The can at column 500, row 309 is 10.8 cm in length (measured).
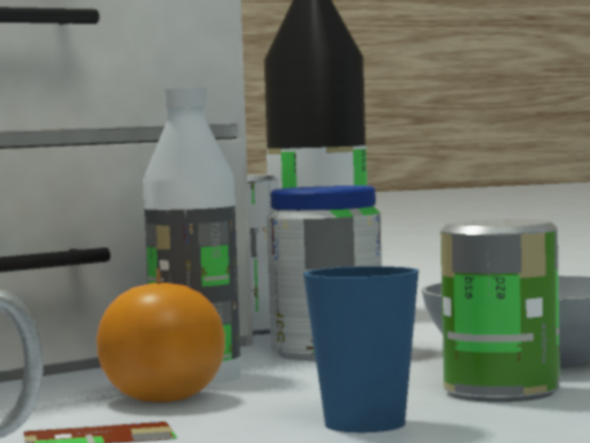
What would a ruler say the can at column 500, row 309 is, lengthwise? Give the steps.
Physical span = 10.8 cm (as stated)
So the length is 10.8 cm.
